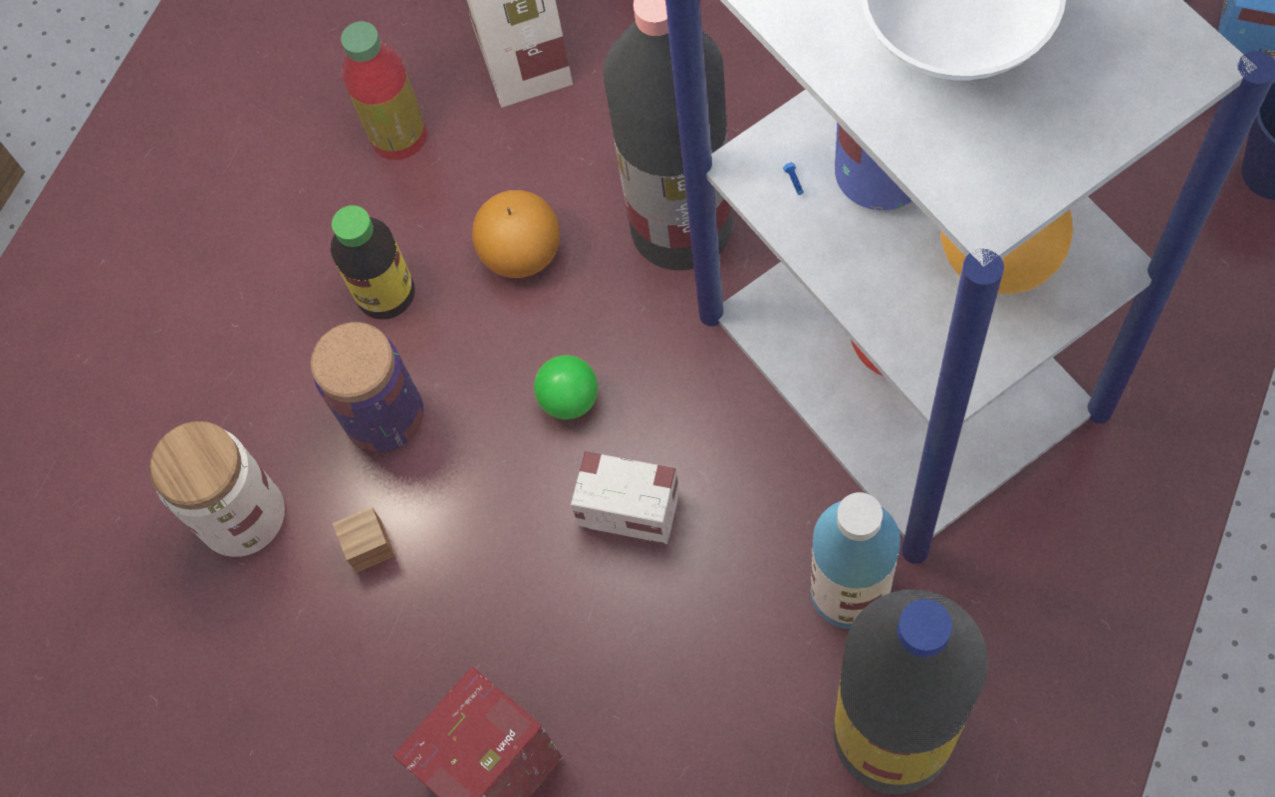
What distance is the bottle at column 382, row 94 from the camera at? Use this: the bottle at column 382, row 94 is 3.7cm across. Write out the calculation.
Physical span = 3.7 cm (given)
Opposite edges: (352, 101), (409, 79)
Apparent span = √((409 − 352)² + (101 − 79)²) = 61 px
Focal length ≈ 1650 px
Depth = focal length × physical span / apparent span = 1650 × 3.7 / 61 = 100.1 cm
